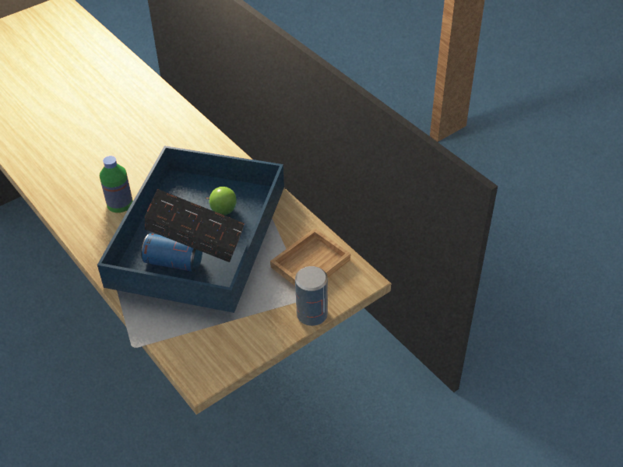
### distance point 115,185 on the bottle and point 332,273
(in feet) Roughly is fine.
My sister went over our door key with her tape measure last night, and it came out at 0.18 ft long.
2 ft

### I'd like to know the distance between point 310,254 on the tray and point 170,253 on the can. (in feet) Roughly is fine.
1 ft

